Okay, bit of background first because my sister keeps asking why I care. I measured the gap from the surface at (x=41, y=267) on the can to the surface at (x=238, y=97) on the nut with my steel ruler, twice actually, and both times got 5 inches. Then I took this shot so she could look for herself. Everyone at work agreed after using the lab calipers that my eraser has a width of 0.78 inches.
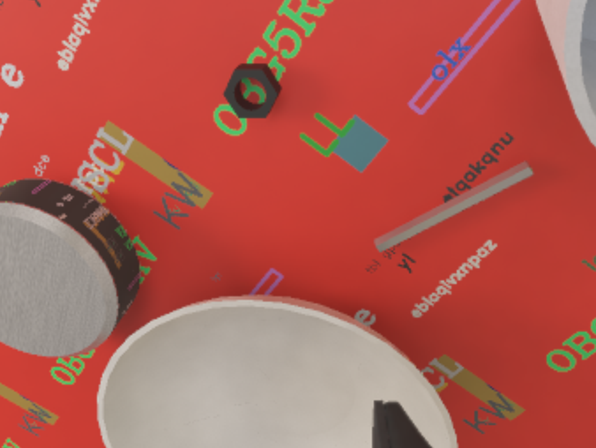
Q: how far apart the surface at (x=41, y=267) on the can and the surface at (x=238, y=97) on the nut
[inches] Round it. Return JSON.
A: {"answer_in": 5}
